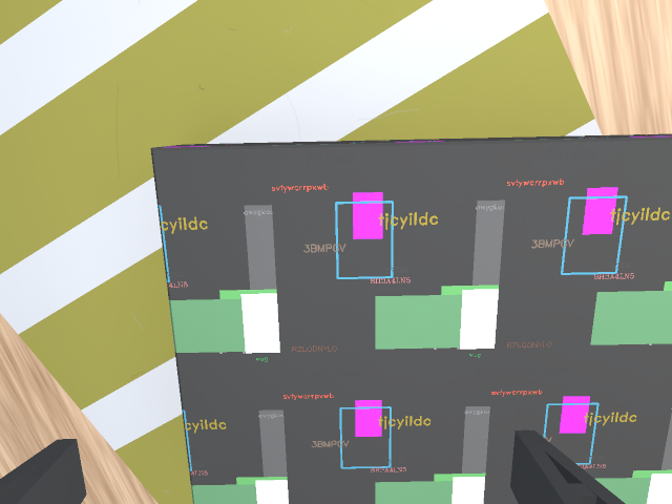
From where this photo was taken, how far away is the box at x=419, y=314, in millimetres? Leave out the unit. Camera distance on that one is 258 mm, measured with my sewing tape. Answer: 258
